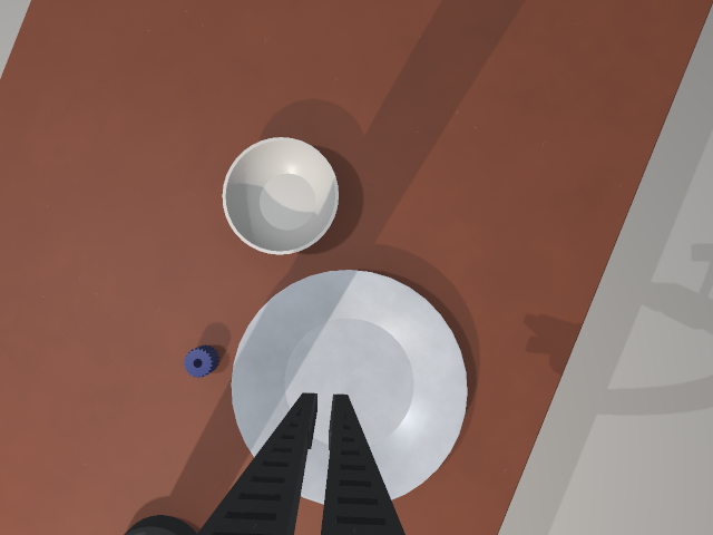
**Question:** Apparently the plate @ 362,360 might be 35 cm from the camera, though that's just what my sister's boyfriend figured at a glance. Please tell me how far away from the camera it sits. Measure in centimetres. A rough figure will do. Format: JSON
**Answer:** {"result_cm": 36}

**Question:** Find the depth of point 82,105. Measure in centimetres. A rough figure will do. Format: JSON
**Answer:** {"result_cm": 38}

